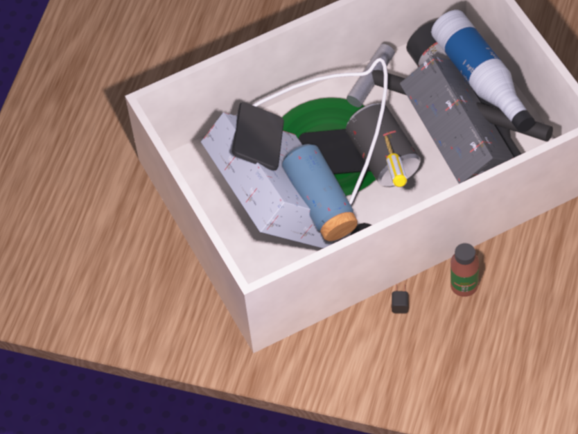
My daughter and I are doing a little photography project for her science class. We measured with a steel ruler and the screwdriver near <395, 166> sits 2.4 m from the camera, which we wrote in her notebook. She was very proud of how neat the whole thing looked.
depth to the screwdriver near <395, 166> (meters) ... 2.4
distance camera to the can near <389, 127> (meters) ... 2.49
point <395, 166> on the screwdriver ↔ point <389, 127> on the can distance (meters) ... 0.1
